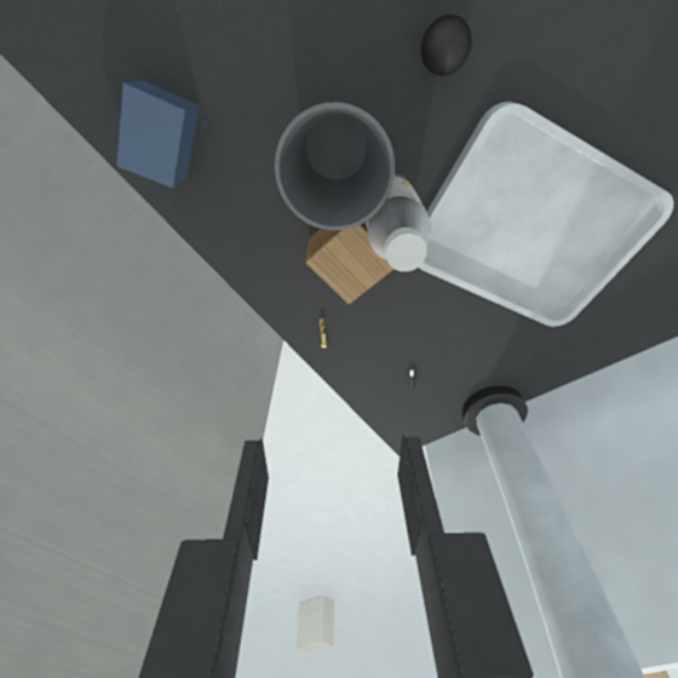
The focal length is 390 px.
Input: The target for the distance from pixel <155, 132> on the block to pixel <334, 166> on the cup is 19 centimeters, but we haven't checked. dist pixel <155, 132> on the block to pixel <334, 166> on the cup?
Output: approx 16 centimeters
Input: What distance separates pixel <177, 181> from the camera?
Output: 36.7 centimeters from the camera.
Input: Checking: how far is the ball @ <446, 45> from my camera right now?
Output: Its depth is about 29.9 centimeters.
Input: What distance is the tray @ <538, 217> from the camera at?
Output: Around 41.1 centimeters.
